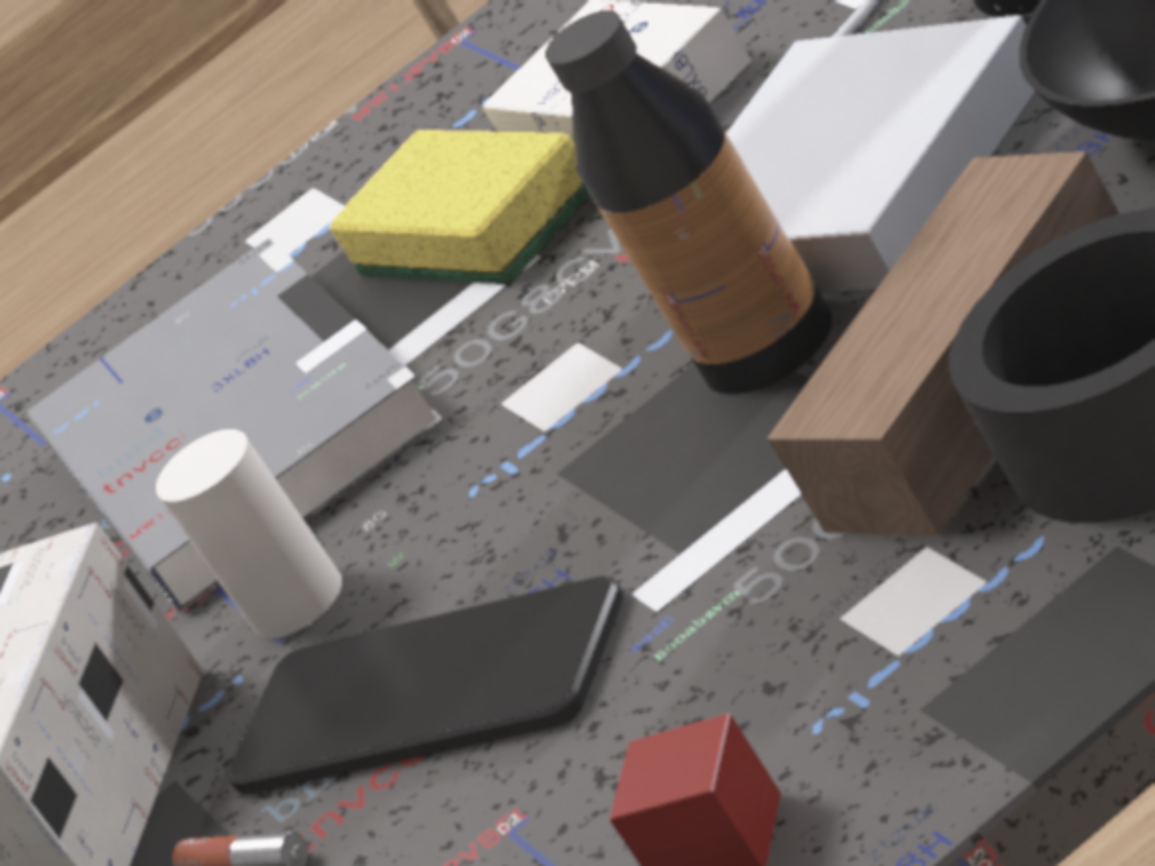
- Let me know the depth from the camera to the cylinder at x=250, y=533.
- 1.54 m
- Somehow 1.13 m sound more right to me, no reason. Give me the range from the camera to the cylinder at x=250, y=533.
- 1.54 m
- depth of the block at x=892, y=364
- 1.41 m
